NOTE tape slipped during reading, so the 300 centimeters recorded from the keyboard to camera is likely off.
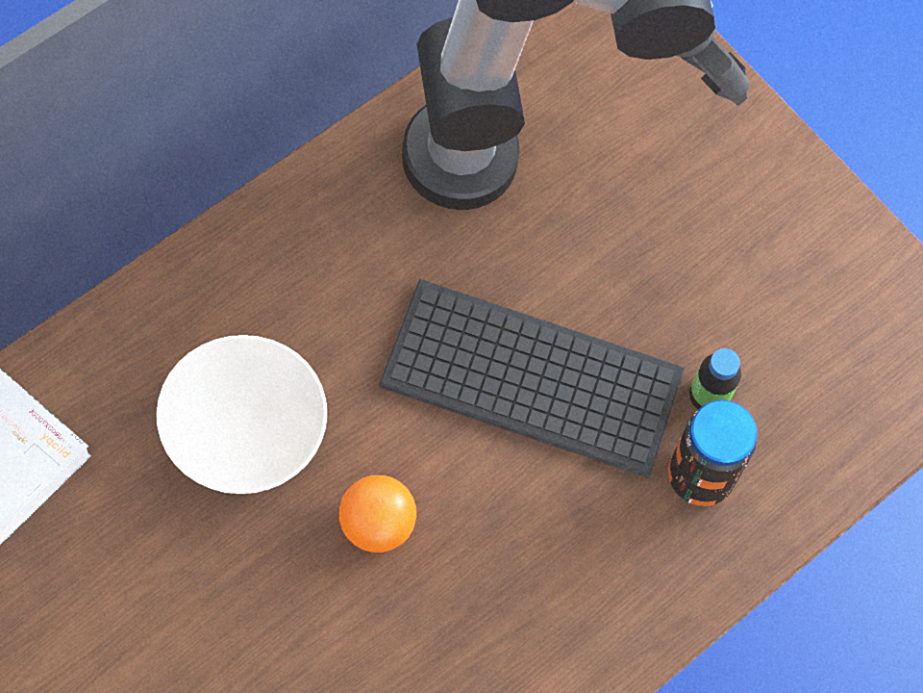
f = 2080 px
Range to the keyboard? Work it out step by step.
Real size: about 13.0 cm
Edge pixels: (513, 432), (550, 322)
Size in pixels = sqrt((550 - 513)^2 + (432 - 322)^2) = 116 px
Distance from the camera = focal length * real size / size in pixels = 2080 * 13.0 / 116 = 233.1 cm
